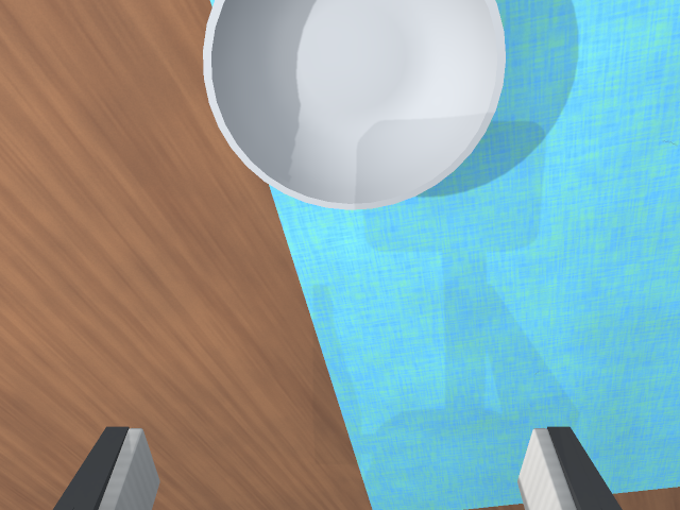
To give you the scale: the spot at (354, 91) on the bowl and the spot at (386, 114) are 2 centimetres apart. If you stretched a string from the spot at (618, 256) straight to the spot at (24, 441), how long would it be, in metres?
0.465 m
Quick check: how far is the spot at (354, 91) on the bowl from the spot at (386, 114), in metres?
0.02 m
